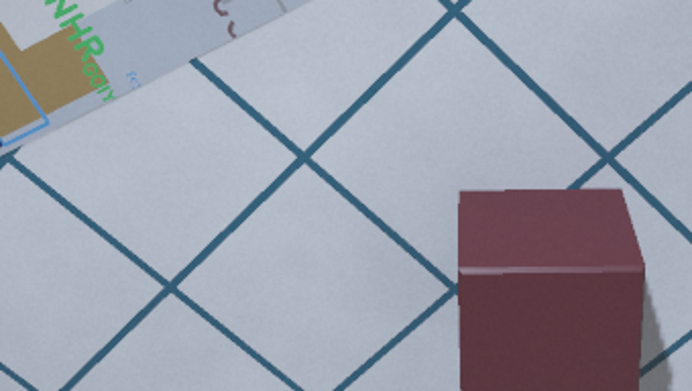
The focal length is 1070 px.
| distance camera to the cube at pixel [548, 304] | 199 mm |
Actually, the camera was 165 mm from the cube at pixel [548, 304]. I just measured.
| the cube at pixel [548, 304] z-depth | 165 mm |
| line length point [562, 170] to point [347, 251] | 42 mm |
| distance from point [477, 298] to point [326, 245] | 40 mm |
